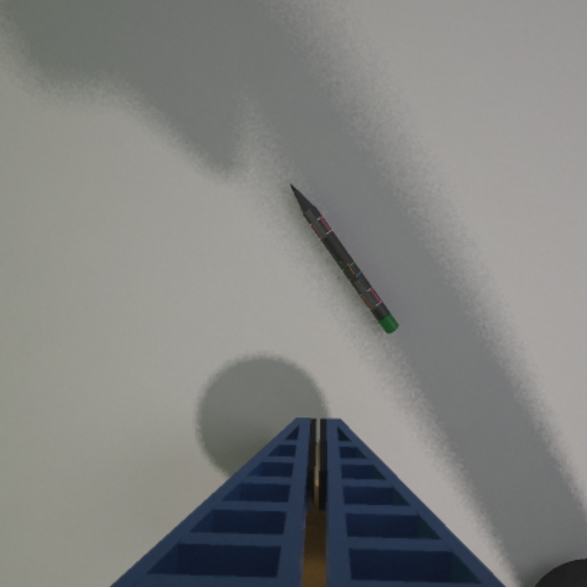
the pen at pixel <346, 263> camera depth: 31 centimeters
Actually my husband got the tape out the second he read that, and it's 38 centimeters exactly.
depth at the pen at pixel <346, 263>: 38 centimeters
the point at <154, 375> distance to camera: 41 centimeters
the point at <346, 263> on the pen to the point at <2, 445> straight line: 33 centimeters
